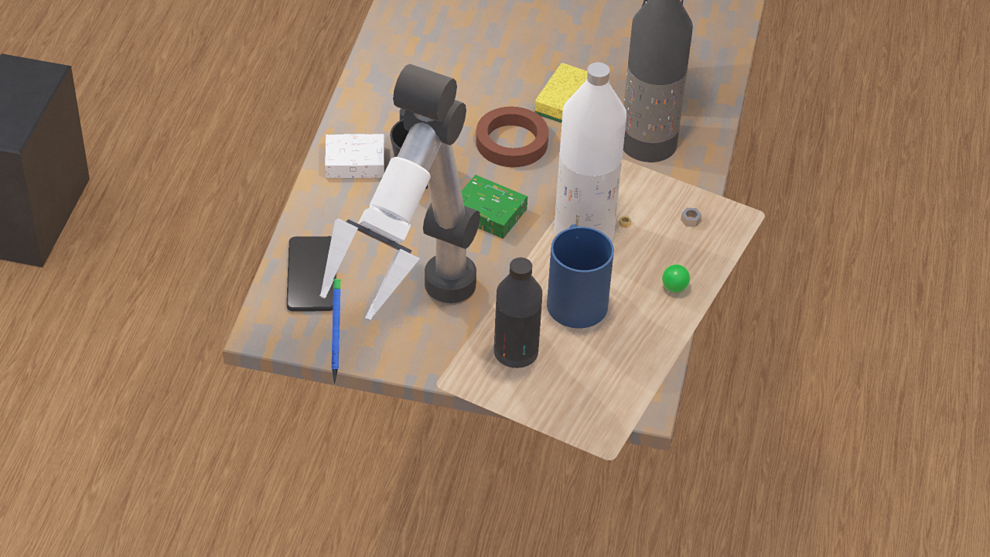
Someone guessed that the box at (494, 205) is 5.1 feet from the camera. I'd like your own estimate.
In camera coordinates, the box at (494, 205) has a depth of 9.5 feet.
